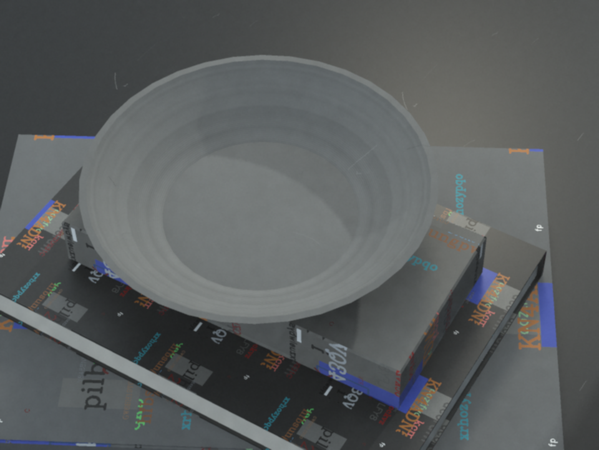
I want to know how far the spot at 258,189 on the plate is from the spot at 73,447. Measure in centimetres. 13.1
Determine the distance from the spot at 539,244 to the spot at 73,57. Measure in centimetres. 27.5
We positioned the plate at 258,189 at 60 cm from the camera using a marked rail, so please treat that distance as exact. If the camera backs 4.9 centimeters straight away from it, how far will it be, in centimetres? 64.9
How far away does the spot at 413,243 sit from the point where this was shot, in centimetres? 55.5
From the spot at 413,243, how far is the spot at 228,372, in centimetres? 8.8
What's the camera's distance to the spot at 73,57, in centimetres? 75.3
